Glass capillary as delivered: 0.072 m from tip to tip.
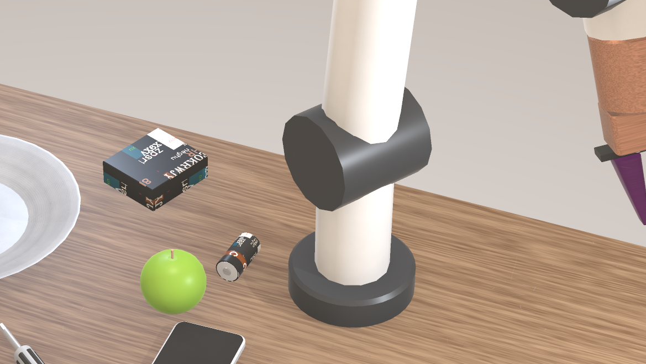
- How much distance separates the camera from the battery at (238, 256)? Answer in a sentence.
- It's roughly 2.03 m from the lens.
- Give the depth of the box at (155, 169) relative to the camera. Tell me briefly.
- Estimated at 2.13 m.
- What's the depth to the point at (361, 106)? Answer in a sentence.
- That's 1.84 m.
